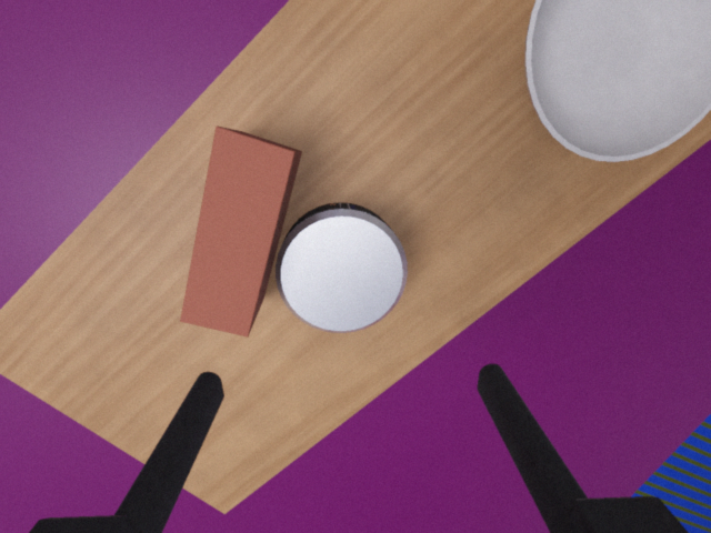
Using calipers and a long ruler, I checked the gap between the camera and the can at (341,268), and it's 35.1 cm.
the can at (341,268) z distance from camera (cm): 35.1
